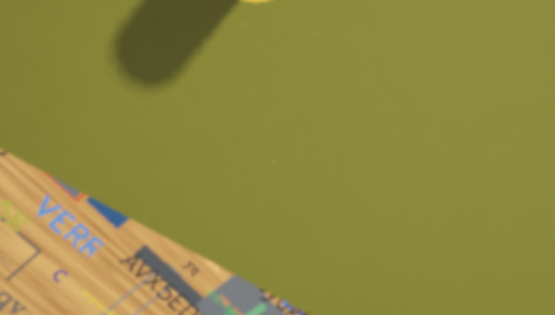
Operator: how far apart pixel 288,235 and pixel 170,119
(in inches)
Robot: I get 3.5 in.
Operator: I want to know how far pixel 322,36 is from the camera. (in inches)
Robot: 12.1 in, roughly.
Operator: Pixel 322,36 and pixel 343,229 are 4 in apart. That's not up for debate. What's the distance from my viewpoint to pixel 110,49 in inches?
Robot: The camera is 11.5 in from pixel 110,49.
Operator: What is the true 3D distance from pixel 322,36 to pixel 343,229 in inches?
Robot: It comes to 4 in.
